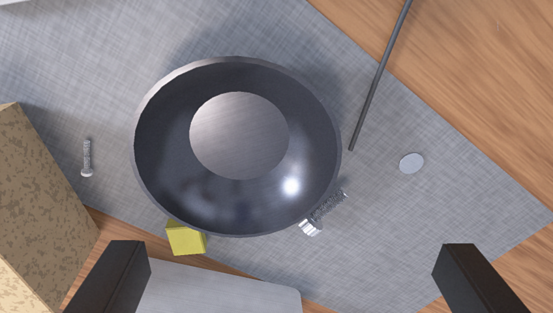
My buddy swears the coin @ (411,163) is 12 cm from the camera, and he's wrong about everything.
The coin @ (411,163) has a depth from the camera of 24.5 cm.
